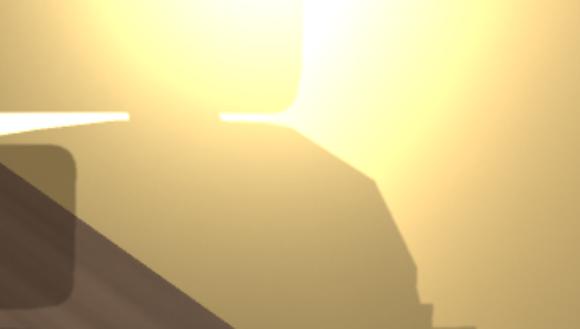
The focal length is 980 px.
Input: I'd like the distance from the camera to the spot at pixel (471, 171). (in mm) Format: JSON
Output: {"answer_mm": 191}
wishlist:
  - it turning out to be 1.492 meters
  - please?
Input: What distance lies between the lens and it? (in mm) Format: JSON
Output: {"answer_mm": 191}
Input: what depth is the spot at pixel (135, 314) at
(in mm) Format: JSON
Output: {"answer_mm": 182}
